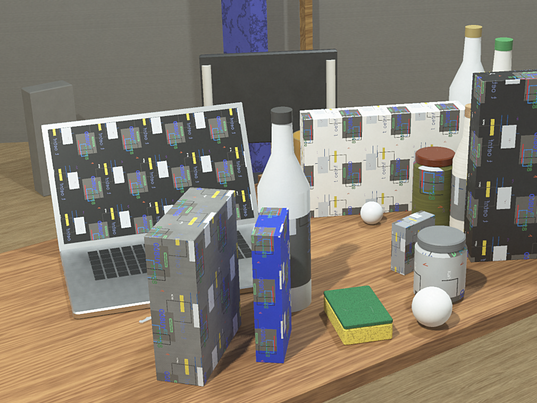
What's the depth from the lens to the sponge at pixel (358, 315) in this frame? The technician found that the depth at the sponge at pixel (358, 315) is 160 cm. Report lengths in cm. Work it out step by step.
Distance: about 160.0 cm (from the question)
There's nothing to calculate: the depth is 160.0 cm.
